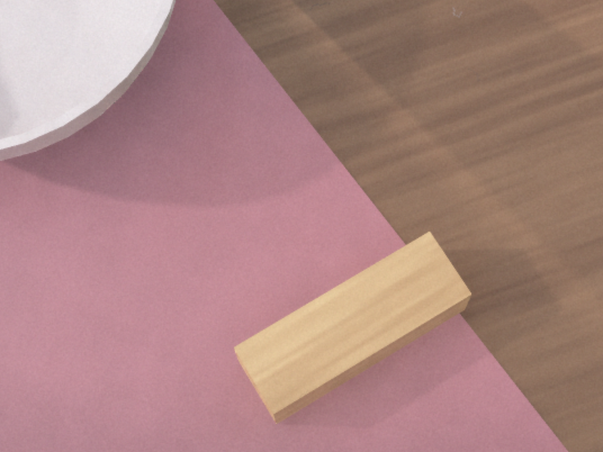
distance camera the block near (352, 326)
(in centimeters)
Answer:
35.3
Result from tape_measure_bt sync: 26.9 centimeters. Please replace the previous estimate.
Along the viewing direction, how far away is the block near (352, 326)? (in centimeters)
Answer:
26.9
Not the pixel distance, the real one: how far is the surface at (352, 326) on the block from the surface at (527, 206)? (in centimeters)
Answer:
5.8
